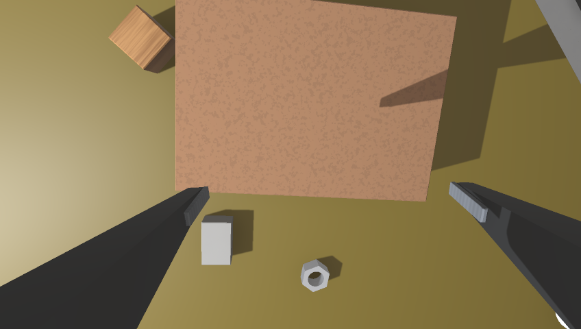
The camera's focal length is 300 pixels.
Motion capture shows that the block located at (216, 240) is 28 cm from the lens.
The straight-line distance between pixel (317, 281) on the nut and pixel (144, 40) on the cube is 27.1 cm.
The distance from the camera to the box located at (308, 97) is 21.6 cm.
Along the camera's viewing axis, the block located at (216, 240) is 28 cm out.
